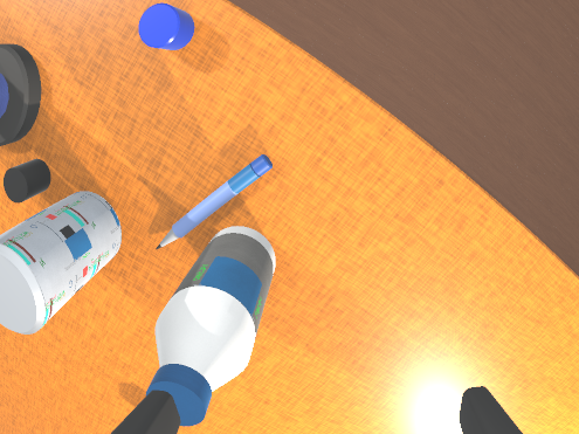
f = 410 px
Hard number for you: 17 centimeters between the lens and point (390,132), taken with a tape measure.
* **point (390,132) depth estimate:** 17 centimeters
